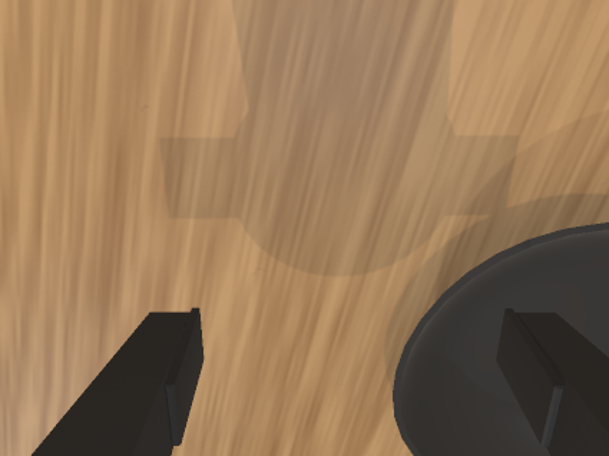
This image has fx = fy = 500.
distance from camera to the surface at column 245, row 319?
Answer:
about 220 millimetres
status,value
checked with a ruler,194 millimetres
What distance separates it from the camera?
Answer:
194 millimetres
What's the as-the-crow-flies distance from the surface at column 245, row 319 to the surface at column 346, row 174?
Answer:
about 69 millimetres
